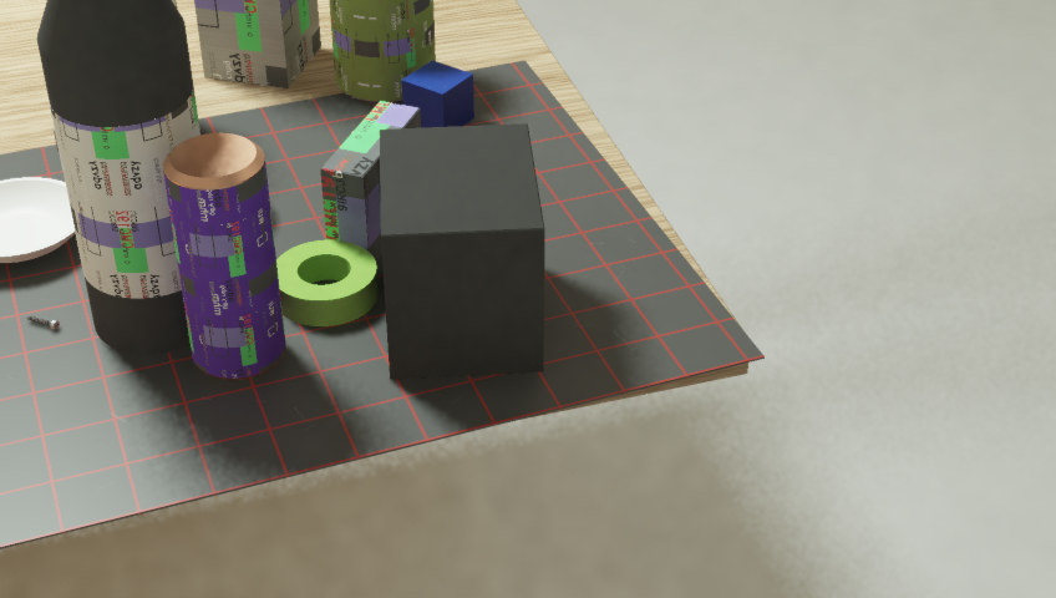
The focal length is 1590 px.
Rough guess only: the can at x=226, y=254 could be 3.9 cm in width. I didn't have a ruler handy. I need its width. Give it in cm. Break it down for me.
Distance from the camera ~ 85.4 cm
Endpoints: (177, 262), (274, 250)
Size in the image = sqrt((274 - 177)**2 + (262 - 250)**2) = 98 px
Real size = distance from the camera * size in the image / focal length = 85.4 * 98 / 1590 = 5.3 cm
